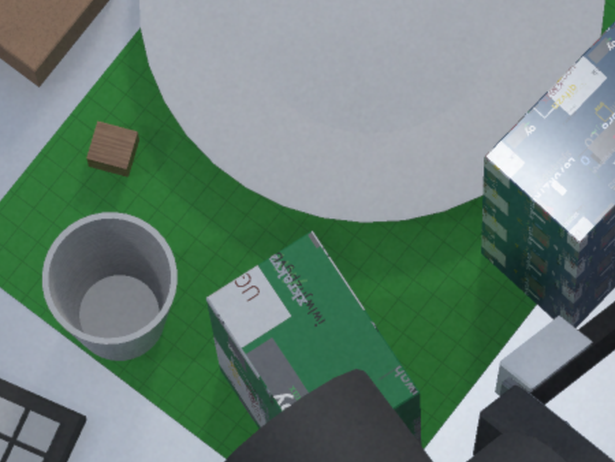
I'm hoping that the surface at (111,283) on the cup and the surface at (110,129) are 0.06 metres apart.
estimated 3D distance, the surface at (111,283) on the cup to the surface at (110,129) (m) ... 0.08
